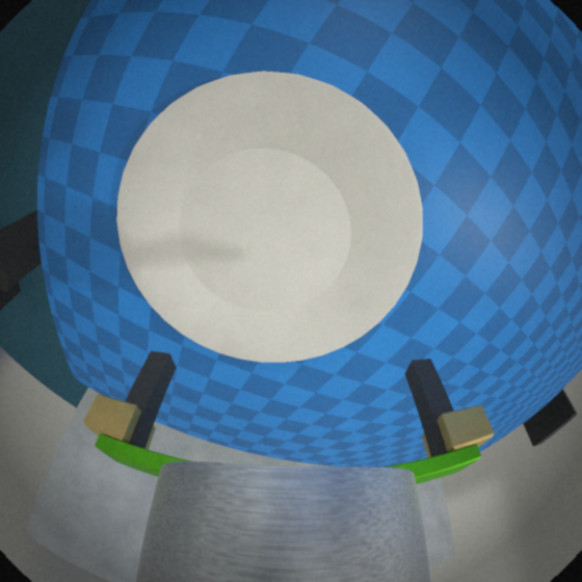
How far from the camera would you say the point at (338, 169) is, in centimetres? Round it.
13 centimetres
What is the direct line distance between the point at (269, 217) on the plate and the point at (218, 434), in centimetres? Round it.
36 centimetres
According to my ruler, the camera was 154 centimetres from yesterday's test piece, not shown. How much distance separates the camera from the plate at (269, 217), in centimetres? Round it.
15 centimetres
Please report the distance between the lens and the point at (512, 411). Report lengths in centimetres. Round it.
34 centimetres
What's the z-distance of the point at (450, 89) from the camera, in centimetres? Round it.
9 centimetres
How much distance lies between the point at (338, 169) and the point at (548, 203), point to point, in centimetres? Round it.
21 centimetres
